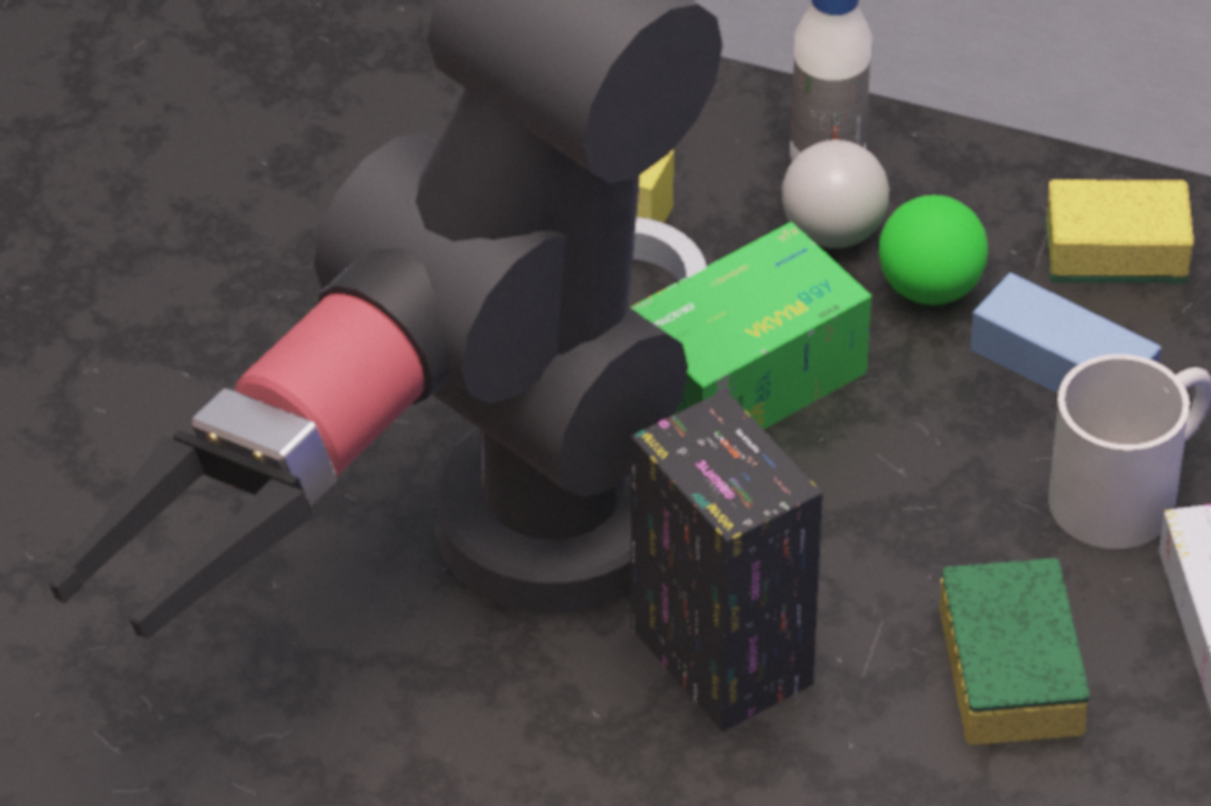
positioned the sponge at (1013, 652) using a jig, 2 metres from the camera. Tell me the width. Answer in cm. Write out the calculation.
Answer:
Depth = 200.0 cm (from the question)
Opposite edges: (952, 664), (1076, 638)
Span in pixels = √((1076 − 952)² + (664 − 638)²) = 127 px
Focal length ≈ 4470 px
Actual span = depth × span in pixels / focal length = 200.0 × 127 / 4470 = 5.7 cm
